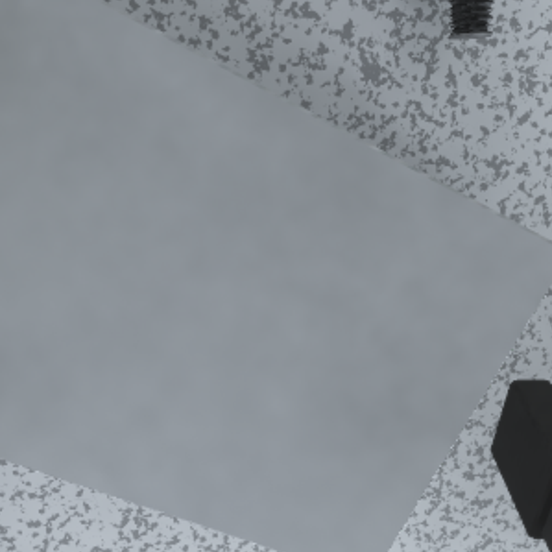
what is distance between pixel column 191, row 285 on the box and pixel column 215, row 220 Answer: 1.6 centimeters
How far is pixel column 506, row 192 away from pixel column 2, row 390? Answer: 15.7 centimeters
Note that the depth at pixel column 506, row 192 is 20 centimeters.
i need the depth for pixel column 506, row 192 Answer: 20 centimeters
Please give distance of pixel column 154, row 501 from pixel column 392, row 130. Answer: 12.6 centimeters
